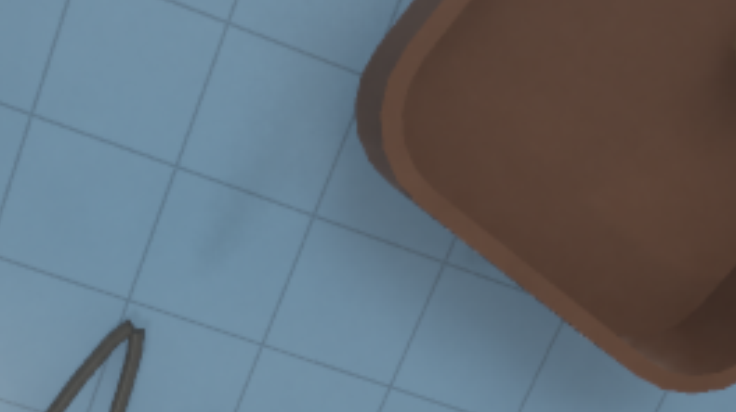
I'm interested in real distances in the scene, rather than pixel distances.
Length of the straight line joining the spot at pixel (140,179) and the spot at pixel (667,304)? Measured point to point, the spot at pixel (140,179) and the spot at pixel (667,304) are 16.4 centimeters apart.
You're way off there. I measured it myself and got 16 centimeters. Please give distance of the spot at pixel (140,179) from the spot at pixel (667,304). The 3D distance between the spot at pixel (140,179) and the spot at pixel (667,304) comes to 16 centimeters.
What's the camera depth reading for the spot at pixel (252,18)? The spot at pixel (252,18) is at a depth of 20.2 centimeters.
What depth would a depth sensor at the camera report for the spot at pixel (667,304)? The z-distance from the camera to the spot at pixel (667,304) is 24.3 centimeters.
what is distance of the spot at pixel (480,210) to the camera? Relative to the camera, the spot at pixel (480,210) sits at a depth of 22.4 centimeters.
